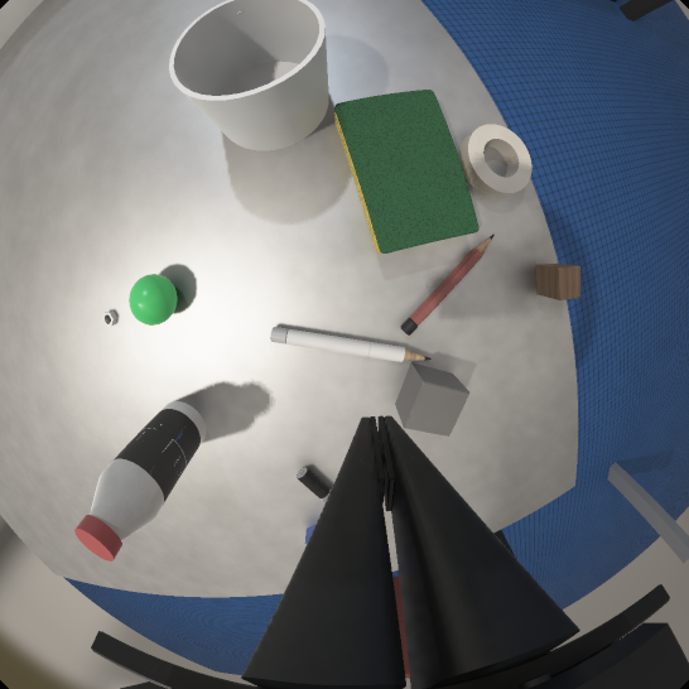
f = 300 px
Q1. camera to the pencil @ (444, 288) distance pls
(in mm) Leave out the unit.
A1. 211

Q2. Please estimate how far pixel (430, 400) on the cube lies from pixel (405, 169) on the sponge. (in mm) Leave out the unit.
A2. 159

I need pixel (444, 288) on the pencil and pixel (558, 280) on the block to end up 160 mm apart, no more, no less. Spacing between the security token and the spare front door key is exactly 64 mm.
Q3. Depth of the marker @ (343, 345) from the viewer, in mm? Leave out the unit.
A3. 220

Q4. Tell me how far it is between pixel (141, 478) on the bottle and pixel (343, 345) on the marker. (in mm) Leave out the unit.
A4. 173

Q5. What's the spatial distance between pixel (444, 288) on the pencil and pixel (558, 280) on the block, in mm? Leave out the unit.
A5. 95

